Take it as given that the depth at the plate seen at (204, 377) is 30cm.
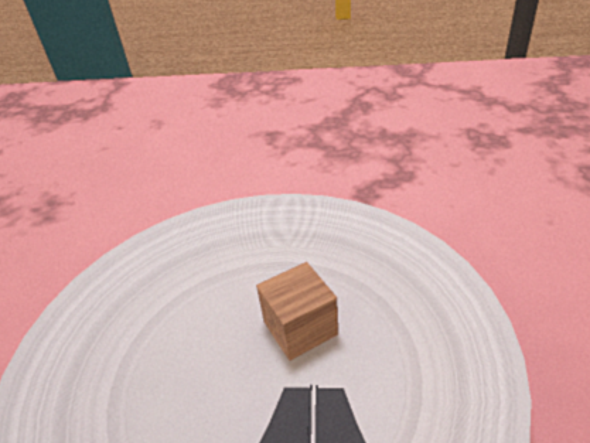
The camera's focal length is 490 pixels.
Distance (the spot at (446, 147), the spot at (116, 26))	338cm
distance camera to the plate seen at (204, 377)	30cm
